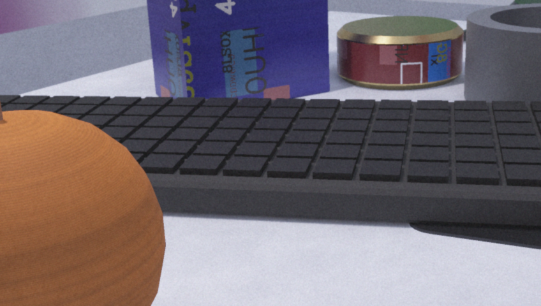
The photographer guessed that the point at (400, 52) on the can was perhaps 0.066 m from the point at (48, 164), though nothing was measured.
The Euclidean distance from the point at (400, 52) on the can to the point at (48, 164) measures 0.334 m.
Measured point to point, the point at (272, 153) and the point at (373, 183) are 0.054 m apart.
